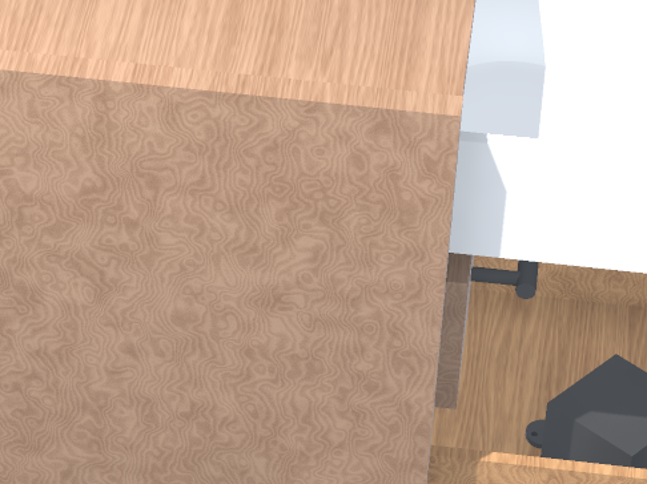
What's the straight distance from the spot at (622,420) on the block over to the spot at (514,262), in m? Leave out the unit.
0.19

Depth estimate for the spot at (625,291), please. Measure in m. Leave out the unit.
2.02

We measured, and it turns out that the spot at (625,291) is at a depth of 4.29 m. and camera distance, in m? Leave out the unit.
4.29

